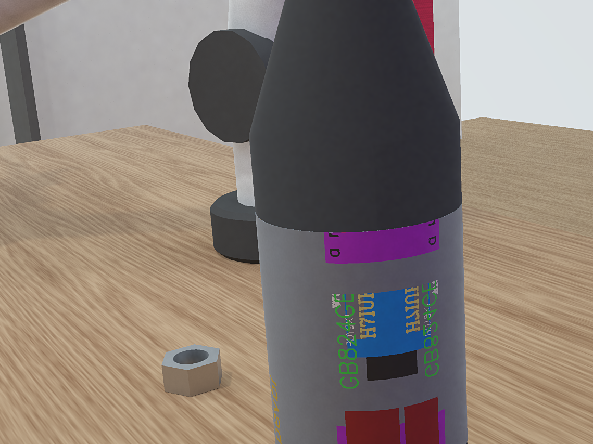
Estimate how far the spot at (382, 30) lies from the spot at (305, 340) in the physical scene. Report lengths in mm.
Straight line: 86 millimeters.

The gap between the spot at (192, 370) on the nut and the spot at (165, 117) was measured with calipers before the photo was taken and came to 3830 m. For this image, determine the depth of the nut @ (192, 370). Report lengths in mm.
The depth is 398 millimeters.

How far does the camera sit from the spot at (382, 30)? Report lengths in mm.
Roughly 225 millimeters.

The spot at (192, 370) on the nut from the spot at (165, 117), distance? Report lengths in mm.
It looks closer to 3830 millimeters, so I'd double-check that 3830 m.

